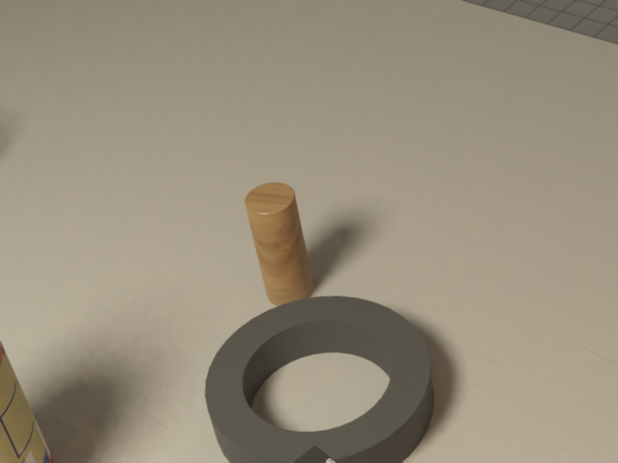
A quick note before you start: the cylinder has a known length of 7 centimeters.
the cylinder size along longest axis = 7 centimeters
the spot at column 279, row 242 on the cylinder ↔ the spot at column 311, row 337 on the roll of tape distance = 5.4 centimeters
